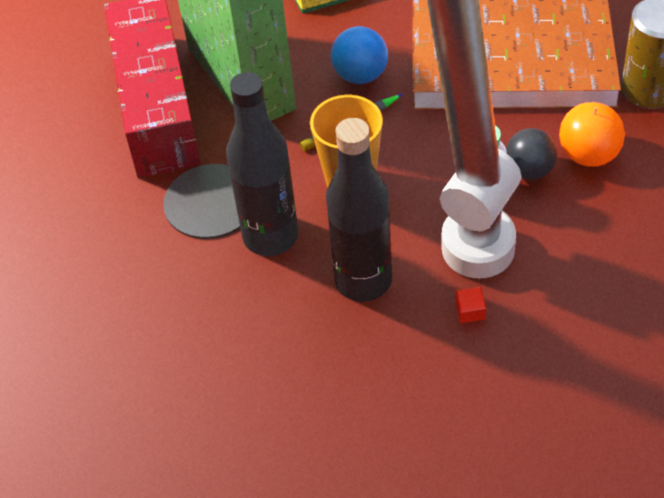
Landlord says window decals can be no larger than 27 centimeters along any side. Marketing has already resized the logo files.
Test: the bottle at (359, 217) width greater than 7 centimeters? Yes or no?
no
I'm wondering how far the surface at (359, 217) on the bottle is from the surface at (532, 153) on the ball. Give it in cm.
25 centimeters
